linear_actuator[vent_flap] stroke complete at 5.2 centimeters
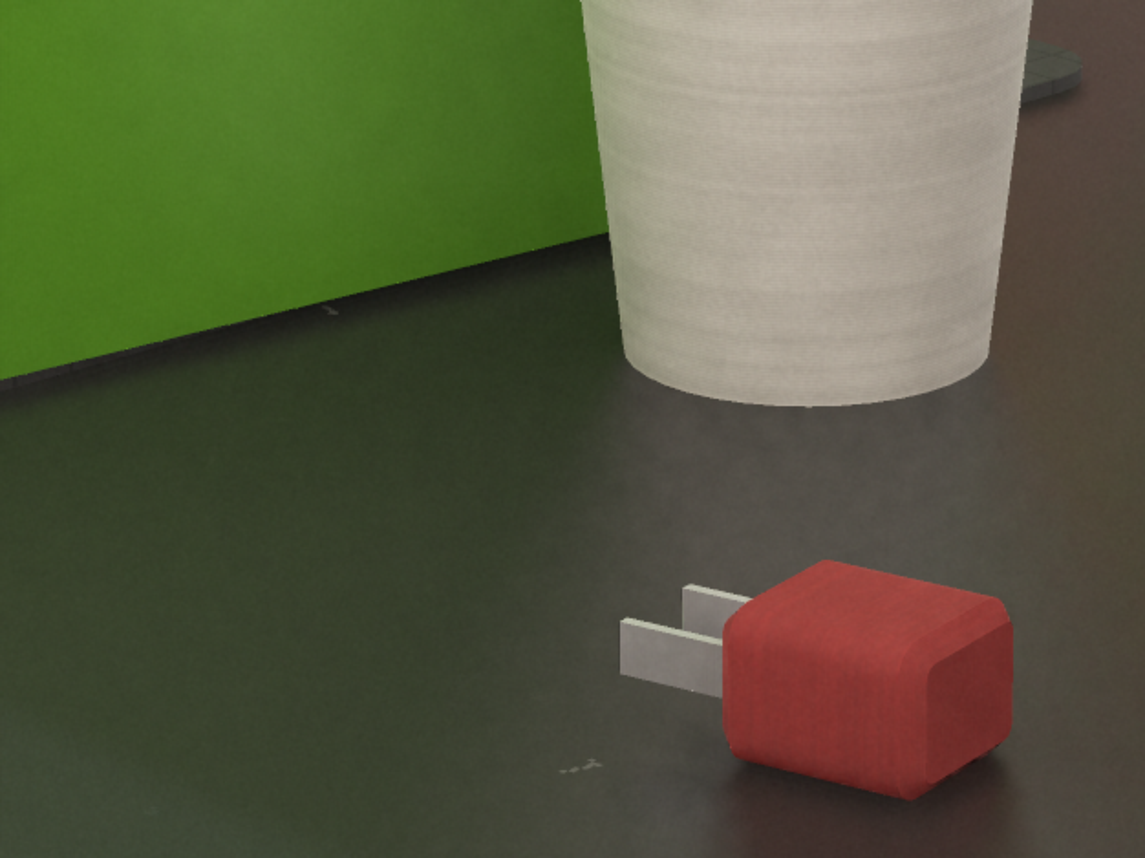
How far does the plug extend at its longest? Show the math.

Distance ≈ 72.1 cm
Edge pixels: (618, 623), (1013, 712)
Size in the image = √((1013 - 618)² + (712 - 623)²) = 405 px
Focal length ≈ 6470 px
Physical size = distance · size in the image / focal length = 72.1 · 405 / 6470 = 4.5 cm
